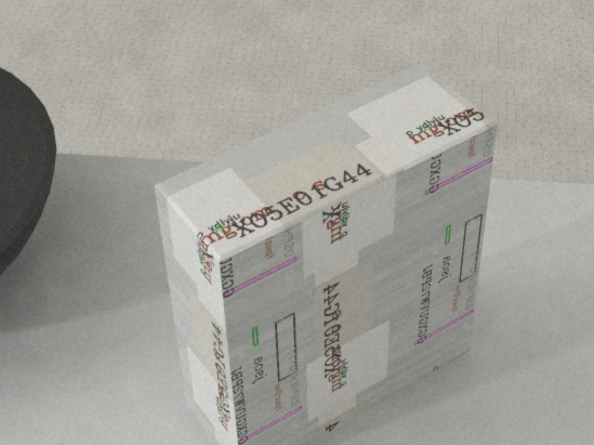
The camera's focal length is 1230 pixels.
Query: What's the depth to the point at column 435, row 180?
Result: 28.7 centimeters
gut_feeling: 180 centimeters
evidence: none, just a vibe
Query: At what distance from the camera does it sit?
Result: 28.7 centimeters
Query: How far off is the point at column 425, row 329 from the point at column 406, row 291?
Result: 2.2 centimeters
